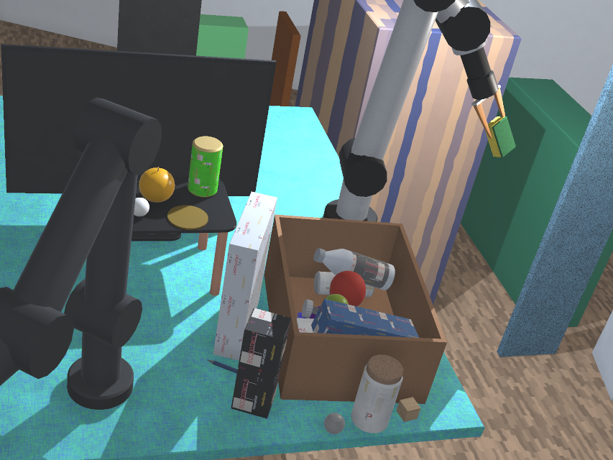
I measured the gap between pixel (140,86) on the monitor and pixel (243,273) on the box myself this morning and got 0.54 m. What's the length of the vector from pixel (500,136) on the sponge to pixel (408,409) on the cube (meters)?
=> 0.78 m
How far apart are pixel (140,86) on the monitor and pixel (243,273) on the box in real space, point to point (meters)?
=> 0.54 m
